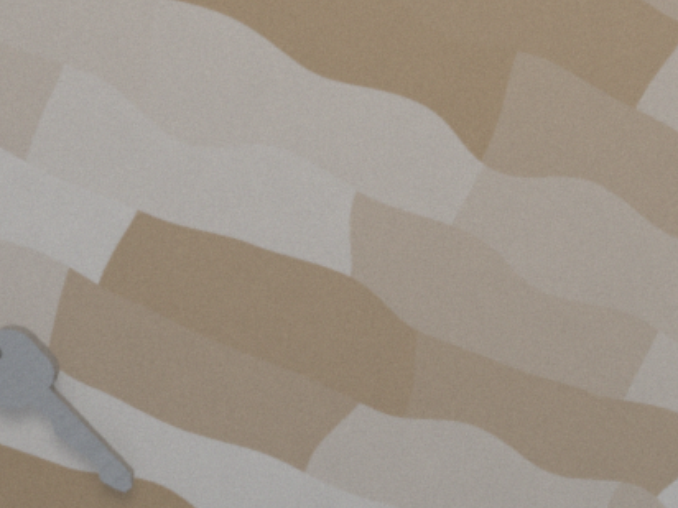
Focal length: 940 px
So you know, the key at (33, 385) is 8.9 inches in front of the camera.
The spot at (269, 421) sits 8.9 inches from the camera.
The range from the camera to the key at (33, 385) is 8.9 inches.
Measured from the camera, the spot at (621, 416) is 8.5 inches away.
